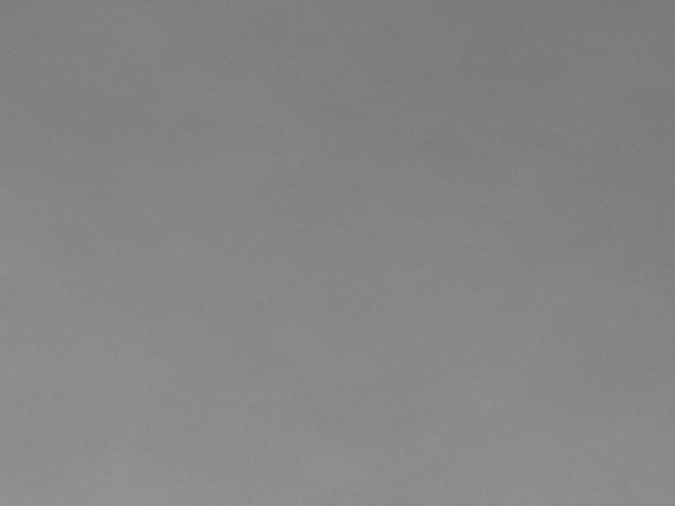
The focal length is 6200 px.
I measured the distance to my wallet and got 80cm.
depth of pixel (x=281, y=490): 97cm.
